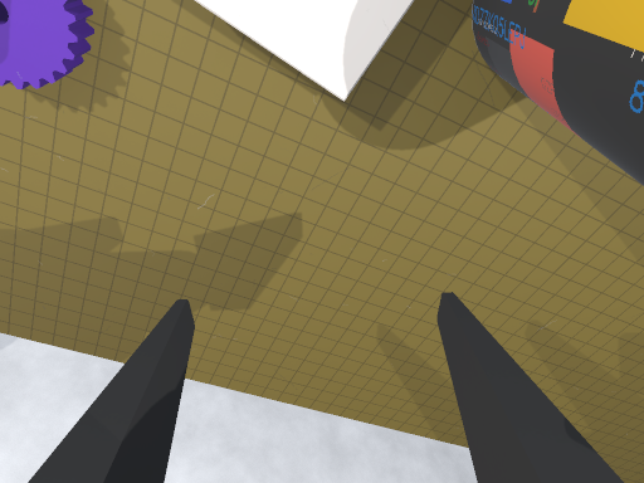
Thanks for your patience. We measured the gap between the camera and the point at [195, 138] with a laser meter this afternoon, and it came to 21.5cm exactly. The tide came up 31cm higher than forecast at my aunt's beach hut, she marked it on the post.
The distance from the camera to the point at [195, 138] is 21.5cm.
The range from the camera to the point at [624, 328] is 30.6cm.
